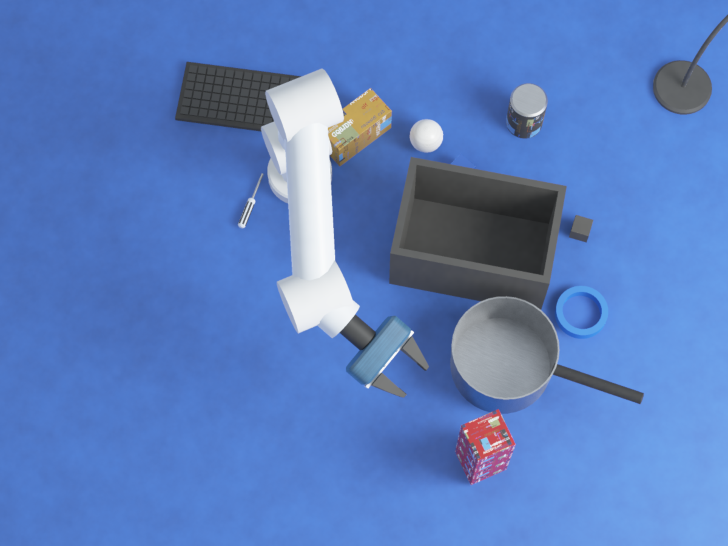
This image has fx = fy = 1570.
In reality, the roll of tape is 0.1 m wide.
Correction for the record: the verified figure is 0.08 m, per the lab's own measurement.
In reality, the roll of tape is 0.08 m wide.
